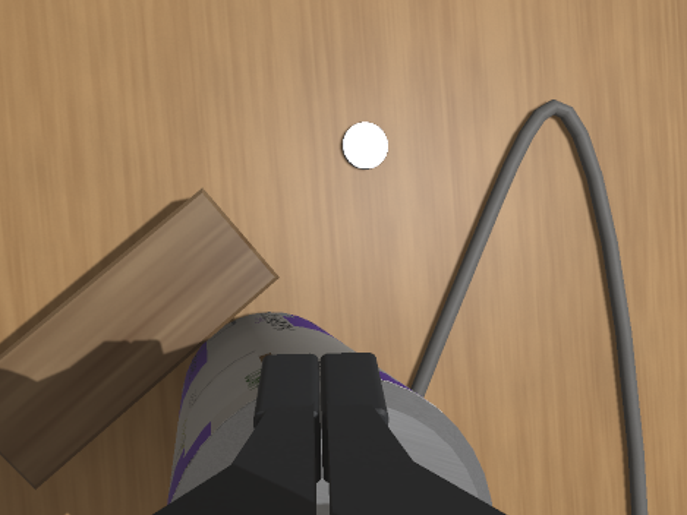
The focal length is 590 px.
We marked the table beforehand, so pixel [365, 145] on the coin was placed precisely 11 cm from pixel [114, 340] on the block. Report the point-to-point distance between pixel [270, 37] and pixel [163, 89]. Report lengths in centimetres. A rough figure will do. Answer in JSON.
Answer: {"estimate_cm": 4}
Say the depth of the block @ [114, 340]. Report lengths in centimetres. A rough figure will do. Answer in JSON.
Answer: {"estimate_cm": 17}
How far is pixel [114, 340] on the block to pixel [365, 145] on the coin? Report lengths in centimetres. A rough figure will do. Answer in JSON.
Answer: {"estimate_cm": 11}
